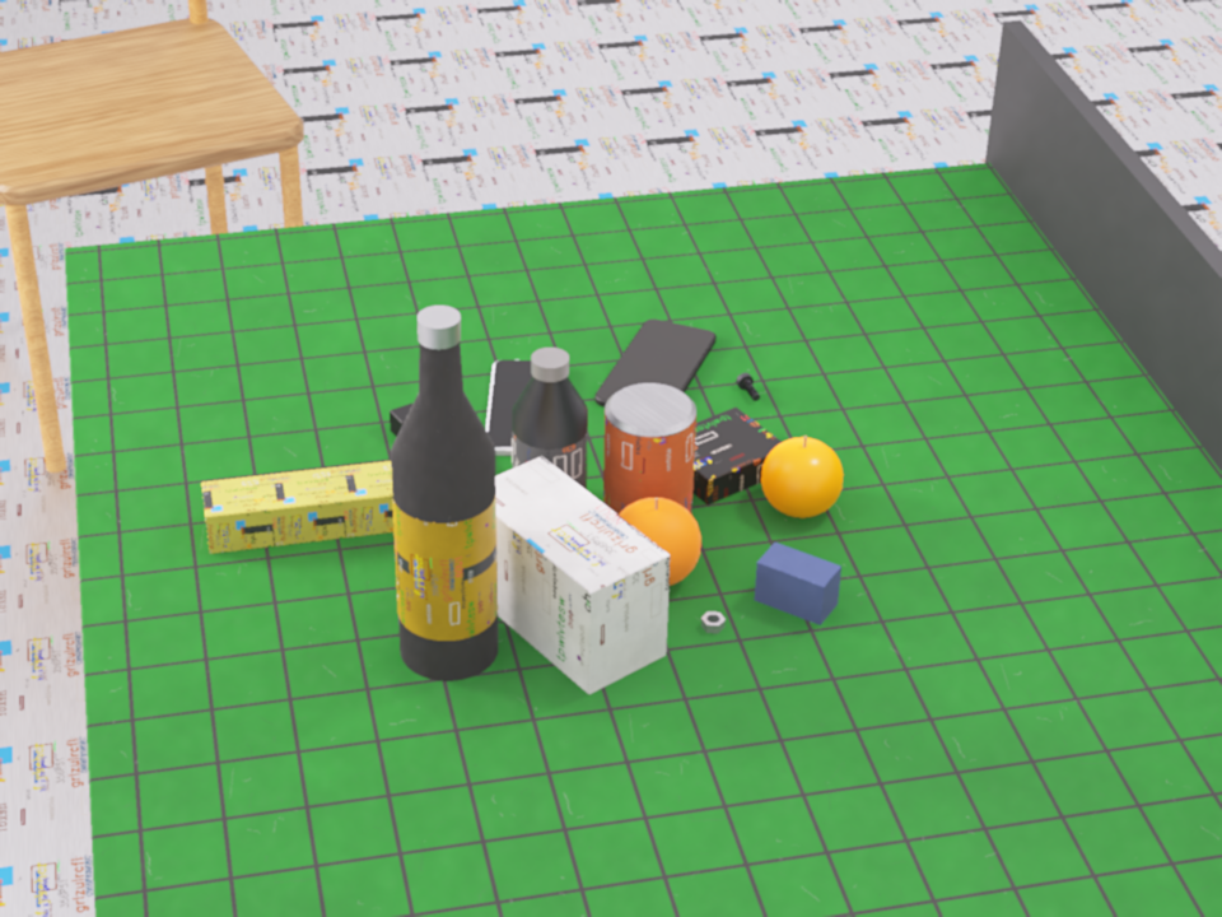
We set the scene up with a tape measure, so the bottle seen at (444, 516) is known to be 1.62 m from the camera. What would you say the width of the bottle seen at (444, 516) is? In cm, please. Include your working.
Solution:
Depth = 162.0 cm (your figure)
Edge pixels: (393, 494), (496, 492)
Size in pixels = √((496 - 393)² + (494 - 492)²) = 103 px
Focal length ≈ 2240 px
Actual size = depth × size in pixels / focal length = 162.0 × 103 / 2240 = 7.4 cm
